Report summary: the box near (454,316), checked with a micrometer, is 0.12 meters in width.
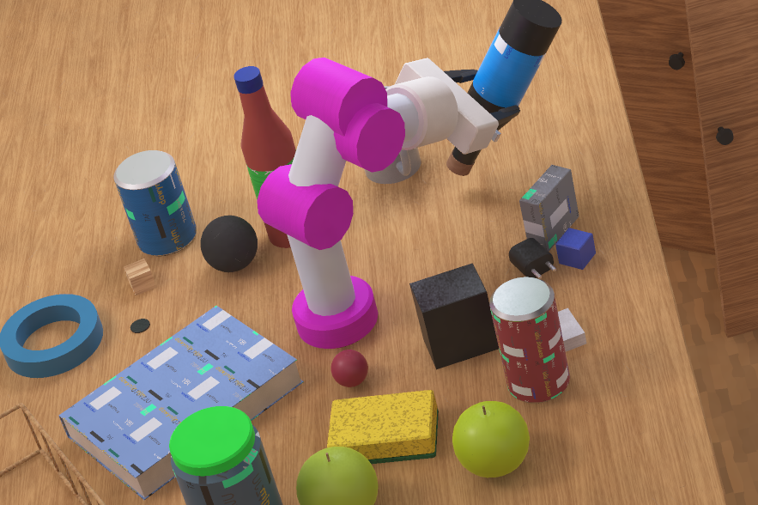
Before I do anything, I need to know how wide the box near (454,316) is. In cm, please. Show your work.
True size ≈ 12.0 cm (as stated)
No estimate is needed, so the answer is 12.0 cm.
